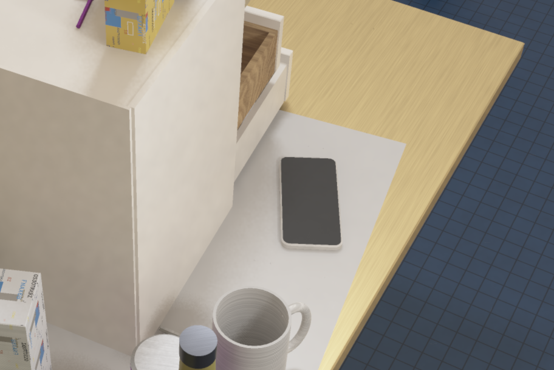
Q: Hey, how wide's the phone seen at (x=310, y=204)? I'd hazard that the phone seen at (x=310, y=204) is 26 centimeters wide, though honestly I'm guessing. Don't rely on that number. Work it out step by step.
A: Depth ≈ 141.7 cm
Edges: (280, 204), (339, 202)
Size in the image = √((339 - 280)² + (204 - 202)²) = 59 px
Focal length ≈ 1160 px
Physical size = depth × size in the image / focal length = 141.7 × 59 / 1160 = 7.2 cm
